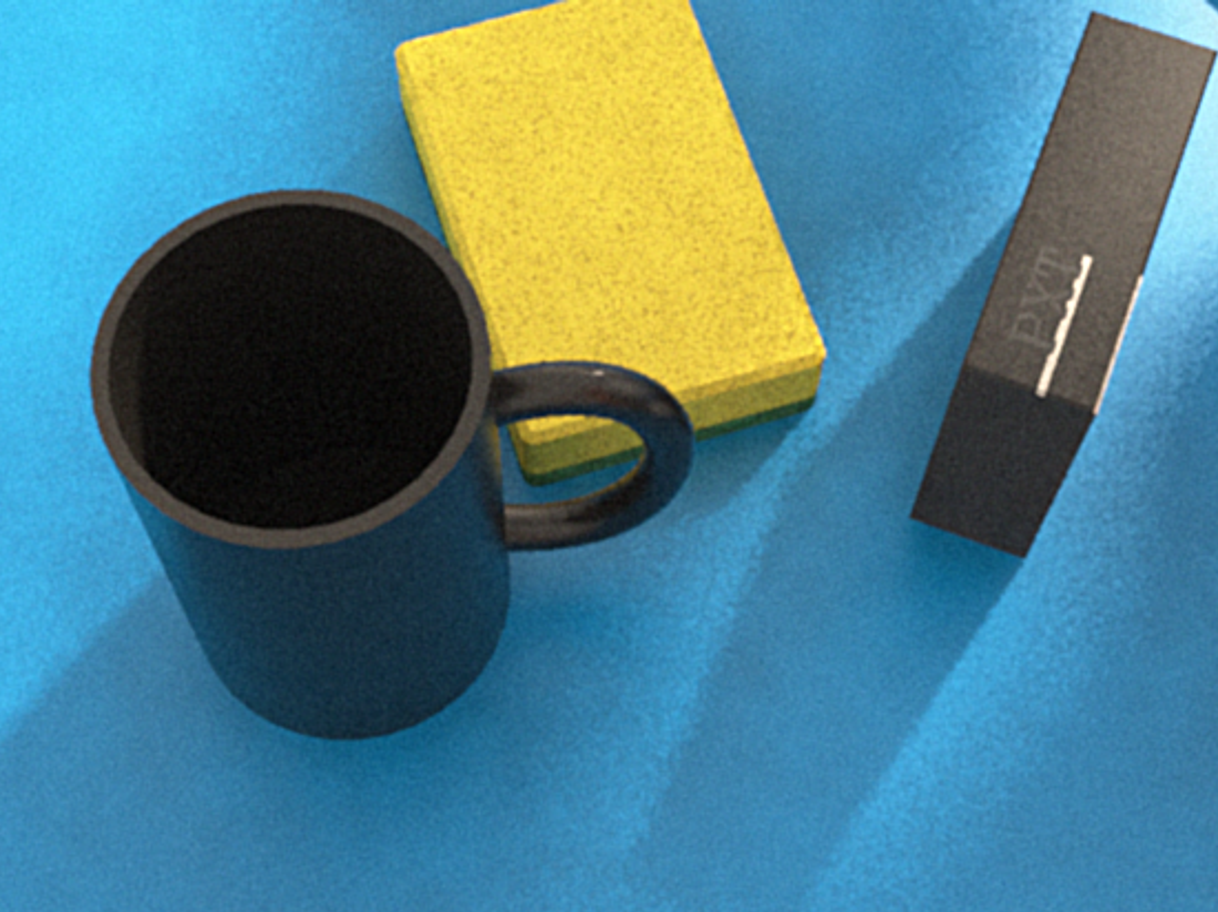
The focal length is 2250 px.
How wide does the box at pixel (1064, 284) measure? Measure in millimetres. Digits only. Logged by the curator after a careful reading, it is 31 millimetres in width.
31
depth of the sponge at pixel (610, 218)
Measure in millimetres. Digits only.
587
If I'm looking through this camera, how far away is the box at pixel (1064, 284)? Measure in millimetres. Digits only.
514
